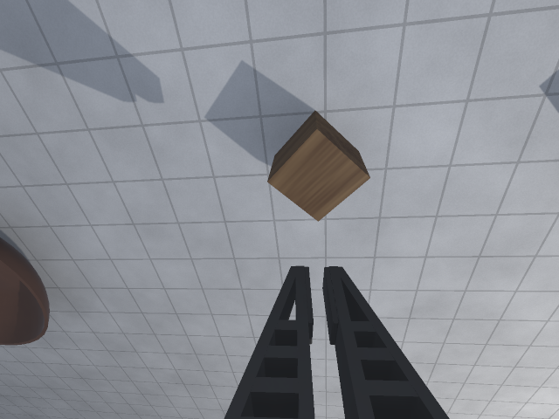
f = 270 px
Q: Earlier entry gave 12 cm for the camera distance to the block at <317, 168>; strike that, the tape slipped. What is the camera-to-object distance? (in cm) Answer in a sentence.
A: That's 12.9 cm.
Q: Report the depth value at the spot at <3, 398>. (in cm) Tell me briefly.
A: About 43.4 cm from the camera.
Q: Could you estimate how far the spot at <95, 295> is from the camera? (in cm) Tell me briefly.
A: Around 26 cm.
